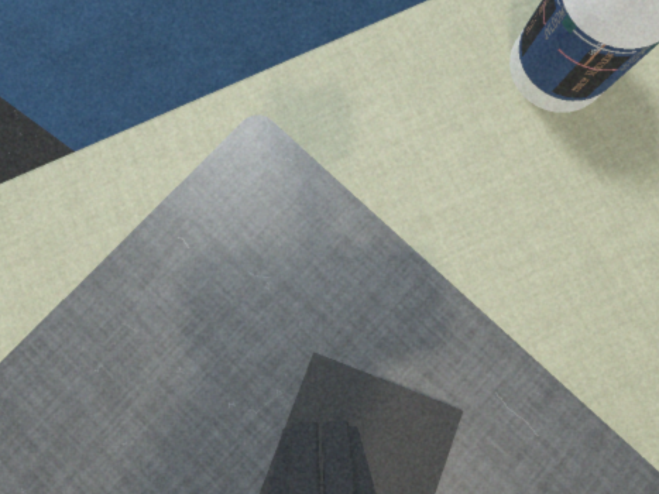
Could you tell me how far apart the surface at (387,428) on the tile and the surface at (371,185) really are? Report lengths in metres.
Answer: approx. 0.12 m
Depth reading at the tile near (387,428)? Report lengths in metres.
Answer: approx. 0.277 m
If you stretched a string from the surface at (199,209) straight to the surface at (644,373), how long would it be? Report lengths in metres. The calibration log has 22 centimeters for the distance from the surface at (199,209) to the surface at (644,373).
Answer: 0.22 m
